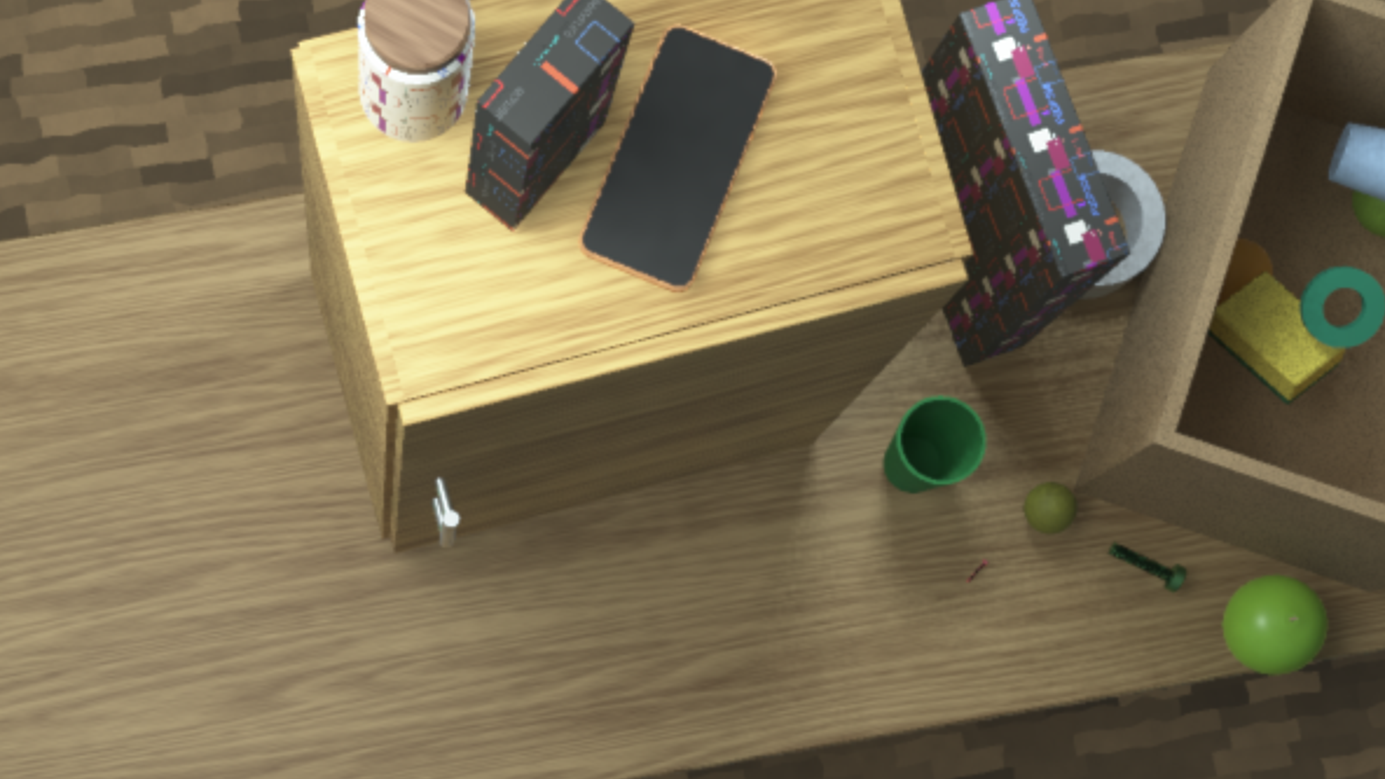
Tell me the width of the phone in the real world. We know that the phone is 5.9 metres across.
5.9 metres can't be right. It looks like about 0.07 metres.
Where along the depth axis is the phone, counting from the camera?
1.58 metres
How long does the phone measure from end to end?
0.16 metres
